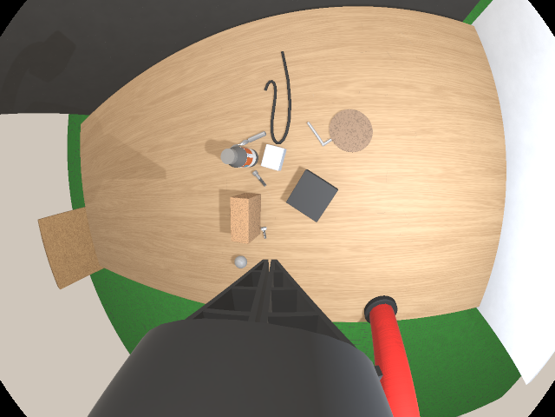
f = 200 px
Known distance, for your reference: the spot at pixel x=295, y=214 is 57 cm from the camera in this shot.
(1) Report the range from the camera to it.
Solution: 57 cm.
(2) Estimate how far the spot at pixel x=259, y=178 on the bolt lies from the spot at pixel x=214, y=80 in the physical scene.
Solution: 37.1 cm.
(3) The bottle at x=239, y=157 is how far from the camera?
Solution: 46.9 cm.
